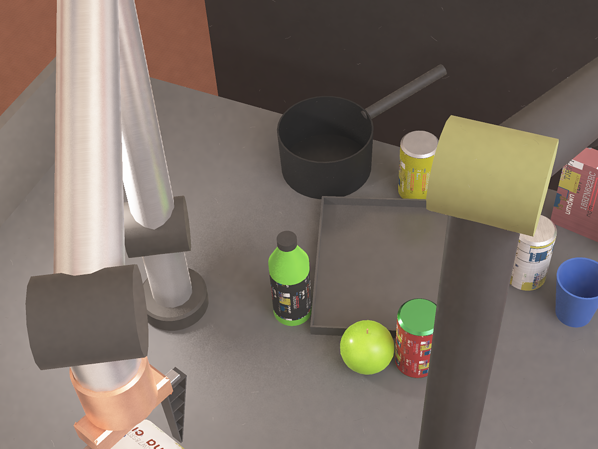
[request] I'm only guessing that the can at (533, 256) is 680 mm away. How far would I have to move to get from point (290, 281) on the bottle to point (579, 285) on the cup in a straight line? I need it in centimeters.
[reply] About 46.2 cm.
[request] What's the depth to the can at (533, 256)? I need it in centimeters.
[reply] 148.3 cm or so.
